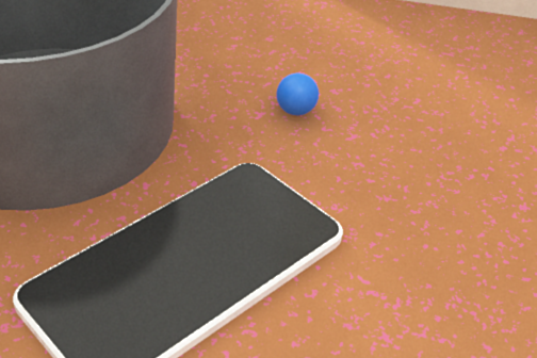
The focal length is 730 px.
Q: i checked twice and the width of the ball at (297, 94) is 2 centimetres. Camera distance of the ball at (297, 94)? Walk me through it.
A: Physical span ≈ 2.0 cm (from the question)
Edges: (276, 94), (318, 94)
Apparent span = 318 - 276 = 42 px
Distance from the camera = focal length * physical span / apparent span = 730 * 2.0 / 42 = 34.8 cm
